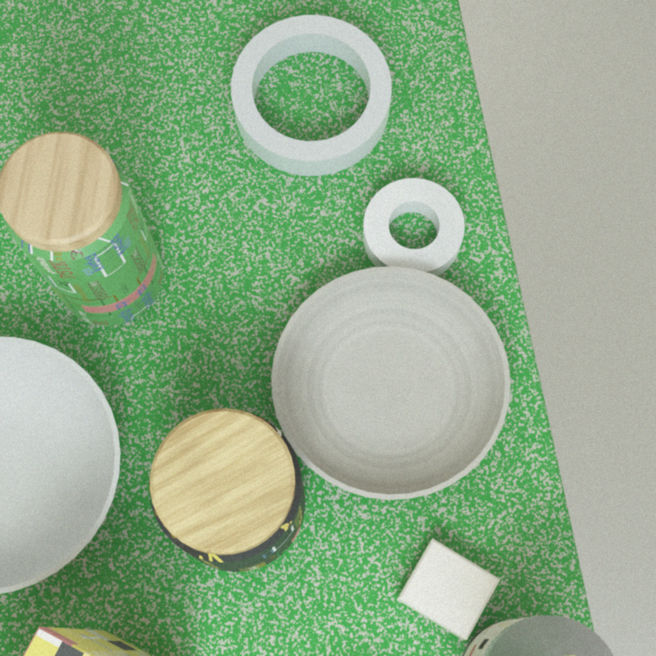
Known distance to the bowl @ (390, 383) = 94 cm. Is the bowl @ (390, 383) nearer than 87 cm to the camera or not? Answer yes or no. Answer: no
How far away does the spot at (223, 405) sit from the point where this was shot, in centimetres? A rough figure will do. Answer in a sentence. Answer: The depth is 94 cm.
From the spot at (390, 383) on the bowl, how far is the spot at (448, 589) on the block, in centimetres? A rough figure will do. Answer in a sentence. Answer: It comes to 17 cm.
